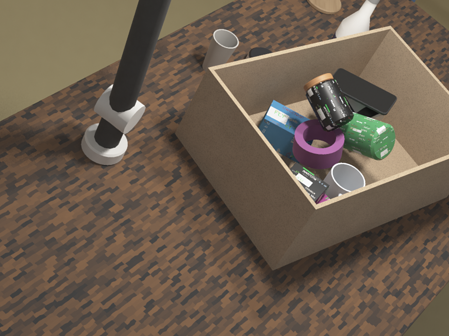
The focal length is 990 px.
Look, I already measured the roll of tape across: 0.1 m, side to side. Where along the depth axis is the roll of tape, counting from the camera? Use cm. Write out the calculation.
True size = 10.0 cm (as stated)
Opposite edges: (293, 140), (342, 148)
Size in the image = √((342 − 293)² + (148 − 140)²) = 50 px
Depth = focal length × true size / size in the image = 990 × 10.0 / 50 = 198.0 cm
